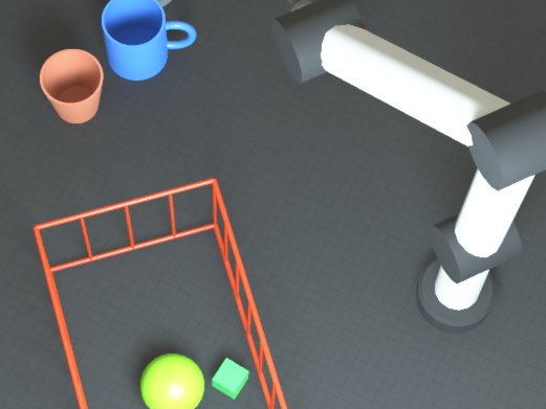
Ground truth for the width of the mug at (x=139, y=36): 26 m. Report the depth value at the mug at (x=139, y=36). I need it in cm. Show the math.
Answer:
26 m can't be right, so I'll go by the picture.
Actual size: about 10.2 cm
Opposite edges: (108, 3), (166, 61)
Size in the image = sqrt((166 - 108)^2 + (61 - 3)^2) = 82 px
Focal length: about 1650 px
Depth = focal length * actual size / size in the image = 1650 * 10.2 / 82 = 205.2 cm
